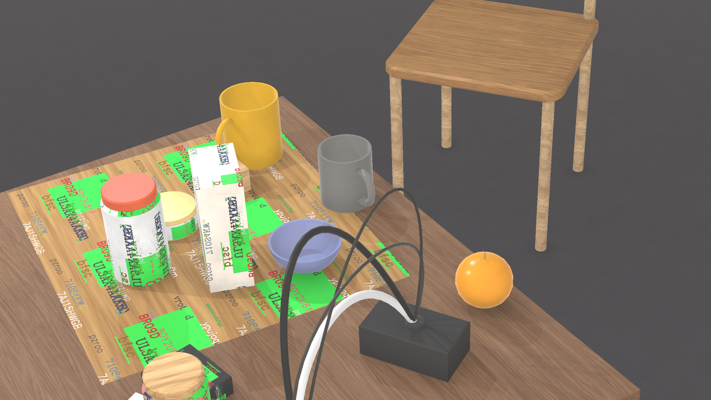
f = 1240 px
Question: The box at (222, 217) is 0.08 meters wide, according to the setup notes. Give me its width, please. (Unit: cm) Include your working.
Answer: Actual size ≈ 8.0 cm (from the question)
No estimate is needed, so the answer is 8.0 cm.
